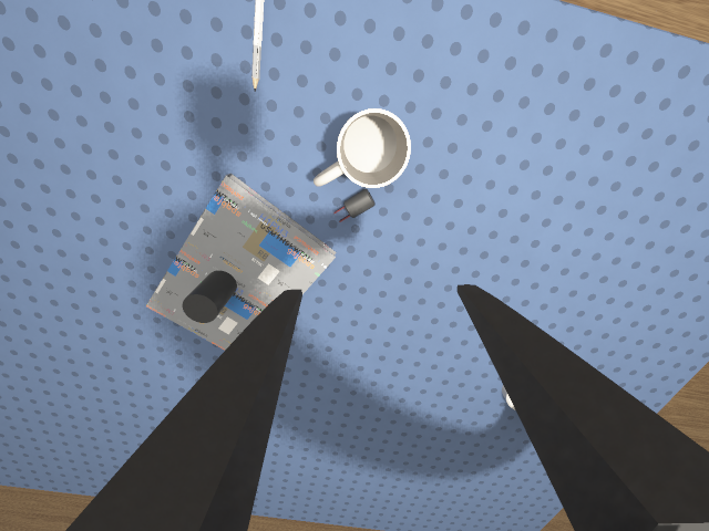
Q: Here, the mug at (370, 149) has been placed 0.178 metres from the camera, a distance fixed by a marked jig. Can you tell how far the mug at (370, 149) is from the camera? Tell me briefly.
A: Depth: 0.178 metres.
